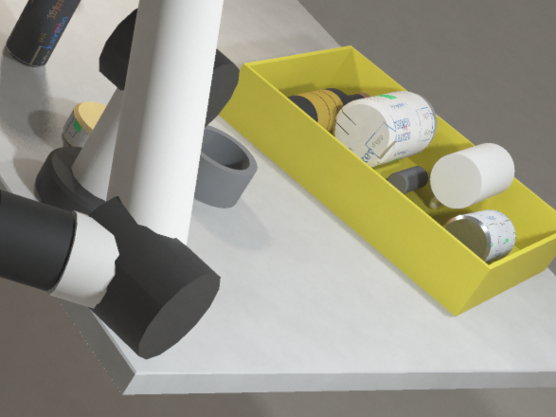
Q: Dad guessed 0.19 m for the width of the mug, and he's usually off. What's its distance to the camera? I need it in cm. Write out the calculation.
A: Physical size ≈ 6.8 cm
Edges: (460, 150), (477, 202)
Apparent size = √((477 − 460)² + (202 − 150)²) = 55 px
Focal length ≈ 1740 px
Distance = focal length × physical size / apparent size = 1740 × 6.8 / 55 = 215.1 cm
